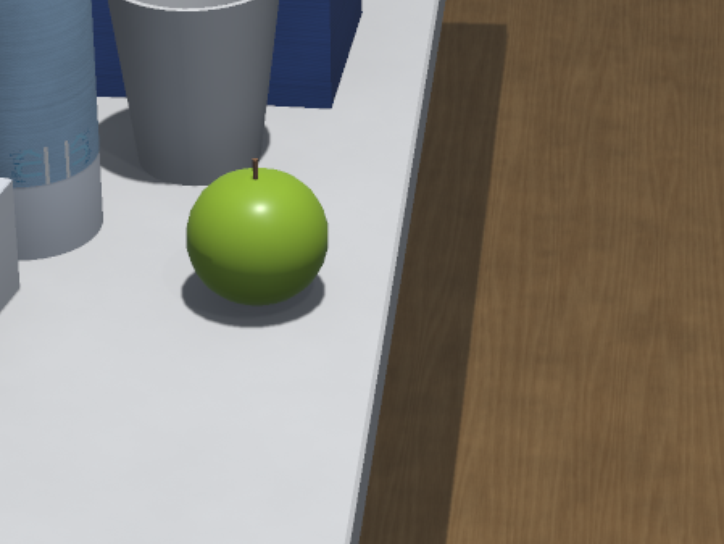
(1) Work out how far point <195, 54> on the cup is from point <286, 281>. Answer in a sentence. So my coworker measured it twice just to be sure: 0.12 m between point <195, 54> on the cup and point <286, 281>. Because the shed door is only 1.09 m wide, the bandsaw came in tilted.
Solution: It comes to 0.12 m.
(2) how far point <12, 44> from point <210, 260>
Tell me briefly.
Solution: Straight line: 0.11 m.
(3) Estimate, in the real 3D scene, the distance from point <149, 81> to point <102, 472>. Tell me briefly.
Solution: Straight line: 0.22 m.
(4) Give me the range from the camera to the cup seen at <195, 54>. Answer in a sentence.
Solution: The camera is 1.36 m from the cup seen at <195, 54>.
